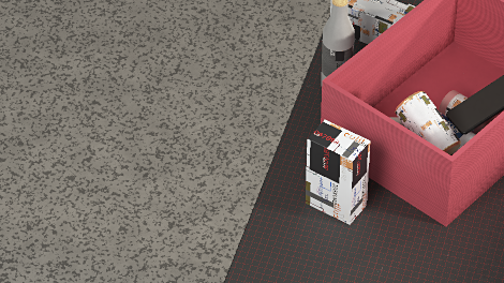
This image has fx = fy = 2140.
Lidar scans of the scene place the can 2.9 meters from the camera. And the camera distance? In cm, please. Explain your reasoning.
Distance from the camera = 290.0 cm (from the question)
So the depth is 290.0 cm.
